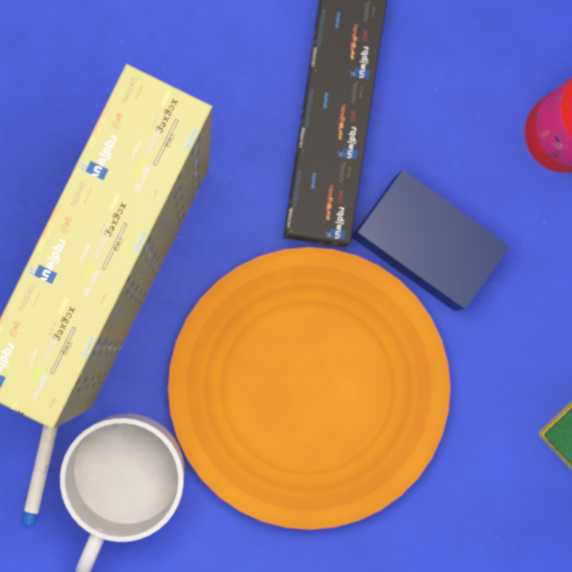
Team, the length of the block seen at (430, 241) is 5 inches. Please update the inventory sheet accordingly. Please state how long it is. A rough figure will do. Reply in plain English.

Along its longest axis, the block seen at (430, 241) measures 5 inches.

